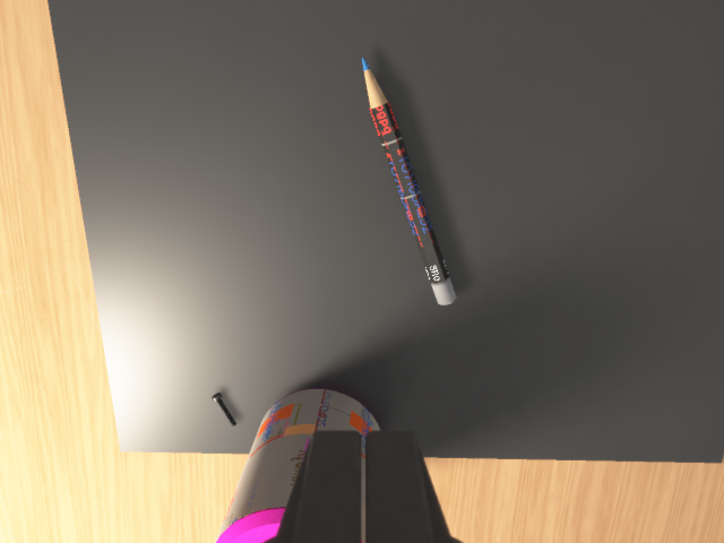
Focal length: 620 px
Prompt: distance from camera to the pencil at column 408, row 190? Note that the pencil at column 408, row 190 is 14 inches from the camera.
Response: 14 inches

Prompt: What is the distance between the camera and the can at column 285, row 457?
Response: 13.2 inches

